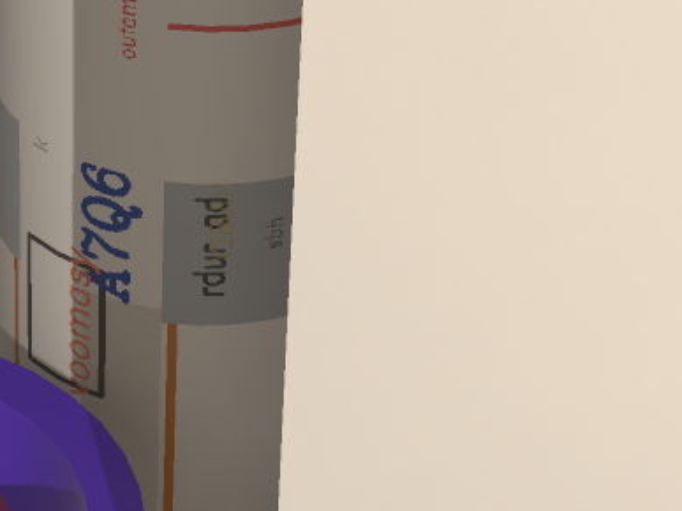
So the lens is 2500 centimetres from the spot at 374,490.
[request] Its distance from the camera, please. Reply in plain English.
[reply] Roughly 42.4 centimetres. The 2500 centimetres figure must have the wrong number or unit.
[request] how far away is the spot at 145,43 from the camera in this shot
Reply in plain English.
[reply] 53.9 centimetres from the camera.
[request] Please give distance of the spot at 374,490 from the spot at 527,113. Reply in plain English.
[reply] My estimate is 5.7 centimetres.
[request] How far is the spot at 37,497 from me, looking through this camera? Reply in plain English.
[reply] Roughly 57.8 centimetres from the viewpoint.
